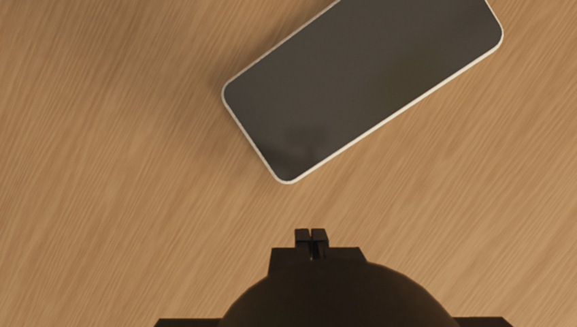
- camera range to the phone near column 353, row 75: 6 inches
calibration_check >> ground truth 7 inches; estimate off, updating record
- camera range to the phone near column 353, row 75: 7 inches
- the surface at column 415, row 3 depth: 7 inches
